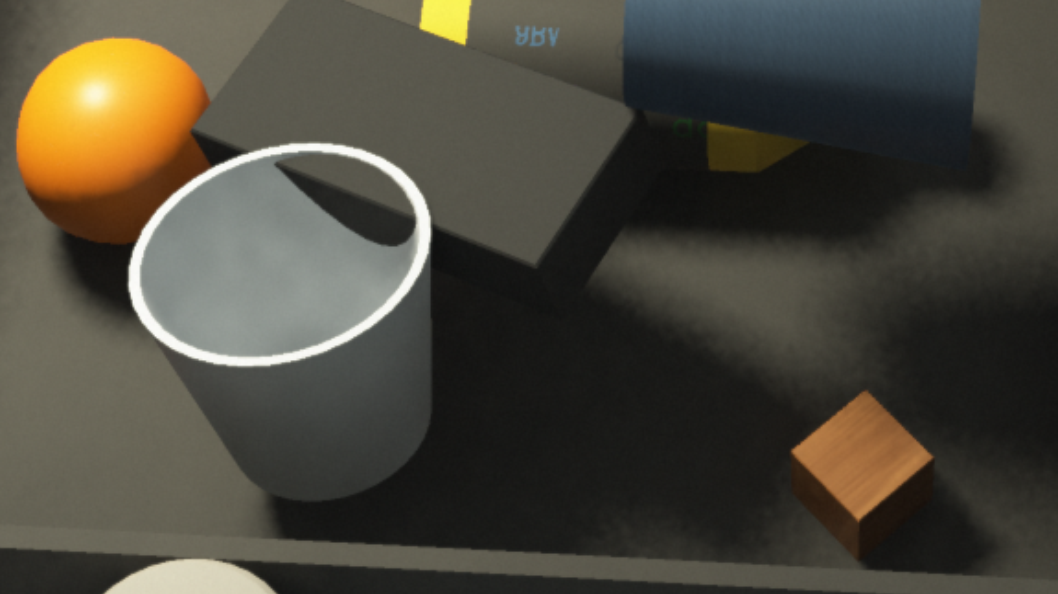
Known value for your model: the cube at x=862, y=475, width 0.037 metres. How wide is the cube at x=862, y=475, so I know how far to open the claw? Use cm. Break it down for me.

Actual size = 3.7 cm (your figure)
So the width is 3.7 cm.
